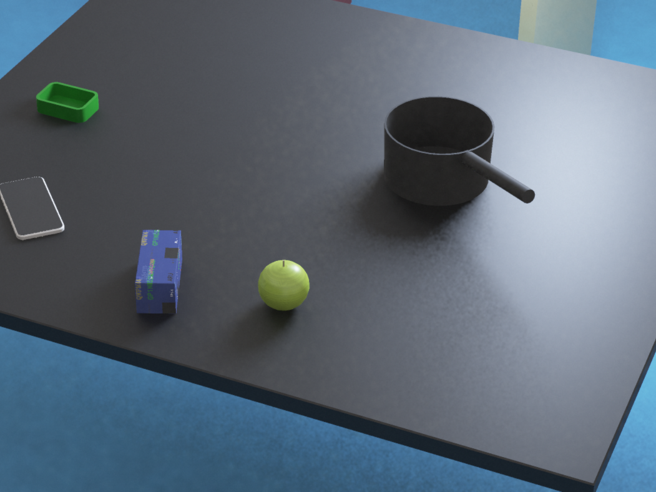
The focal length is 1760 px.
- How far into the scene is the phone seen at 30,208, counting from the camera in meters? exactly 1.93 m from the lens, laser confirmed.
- The distance between the lens and the phone seen at 30,208 is 1.93 m.
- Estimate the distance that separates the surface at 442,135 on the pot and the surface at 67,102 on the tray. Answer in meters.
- A string stretched from the surface at 442,135 on the pot to the surface at 67,102 on the tray would measure 0.45 m.
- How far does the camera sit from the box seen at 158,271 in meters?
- The box seen at 158,271 is at a depth of 1.79 m.
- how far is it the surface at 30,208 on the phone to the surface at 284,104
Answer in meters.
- Taking depth into account, the surface at 30,208 on the phone and the surface at 284,104 are 0.36 m apart.
